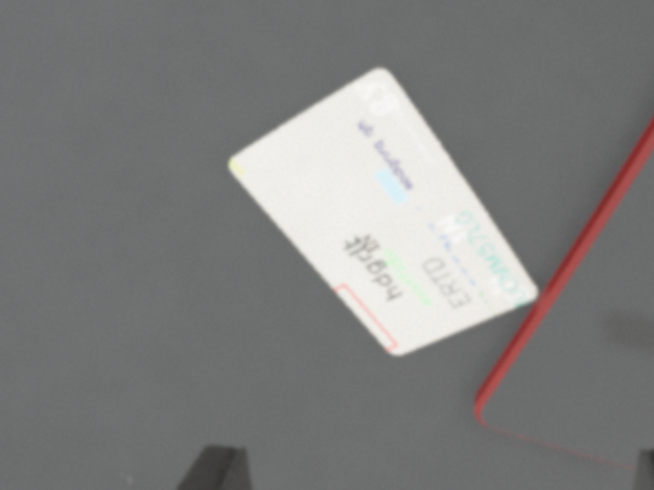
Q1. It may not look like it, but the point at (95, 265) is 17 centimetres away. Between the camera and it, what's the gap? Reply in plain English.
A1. No need to estimate: it's 17 centimetres.

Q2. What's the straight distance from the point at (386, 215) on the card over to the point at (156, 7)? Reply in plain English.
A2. It comes to 6.2 centimetres.

